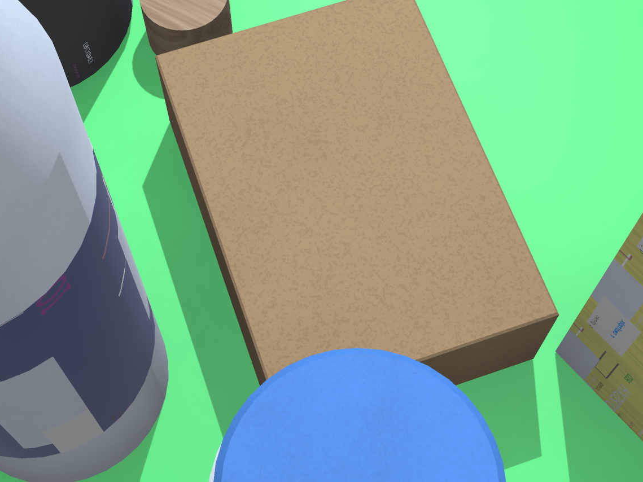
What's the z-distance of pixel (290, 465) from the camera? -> Along the camera's viewing axis, pixel (290, 465) is 0.265 meters out.
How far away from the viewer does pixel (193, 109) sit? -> Along the camera's viewing axis, pixel (193, 109) is 0.396 meters out.
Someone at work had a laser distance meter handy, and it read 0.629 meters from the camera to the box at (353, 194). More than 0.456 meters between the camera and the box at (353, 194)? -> Yes.
